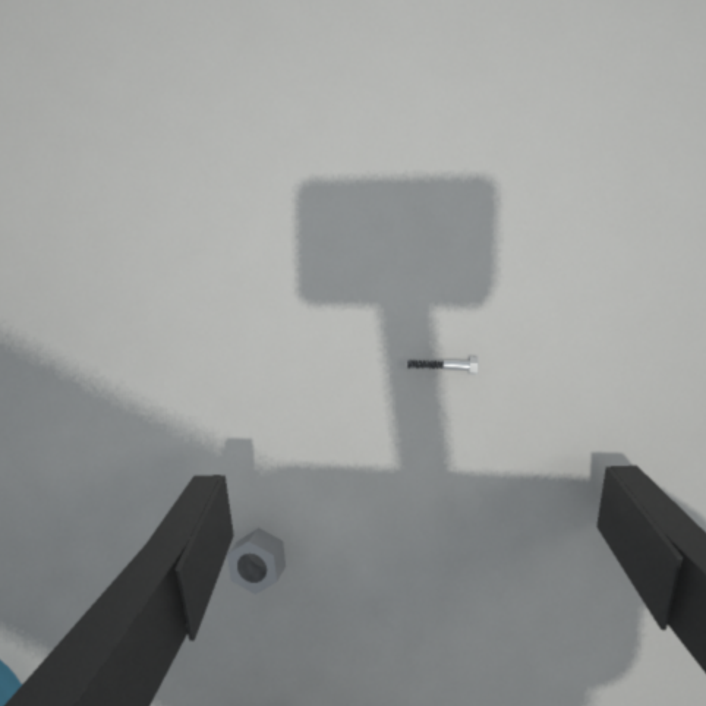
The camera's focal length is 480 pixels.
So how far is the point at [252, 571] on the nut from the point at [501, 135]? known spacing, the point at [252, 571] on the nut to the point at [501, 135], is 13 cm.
13 cm
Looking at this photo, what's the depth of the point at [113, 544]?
15 cm
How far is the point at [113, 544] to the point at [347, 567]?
7.2 cm
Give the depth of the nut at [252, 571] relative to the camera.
13.8 cm
